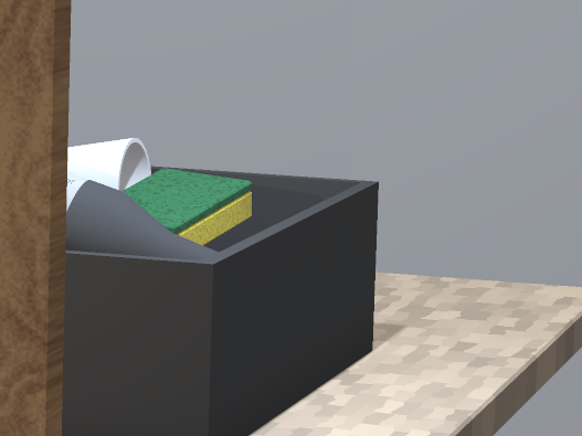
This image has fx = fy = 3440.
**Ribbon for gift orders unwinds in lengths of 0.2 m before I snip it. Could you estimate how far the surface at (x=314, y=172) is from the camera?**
5.46 m or so.

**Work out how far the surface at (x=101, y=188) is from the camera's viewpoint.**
2.21 m.

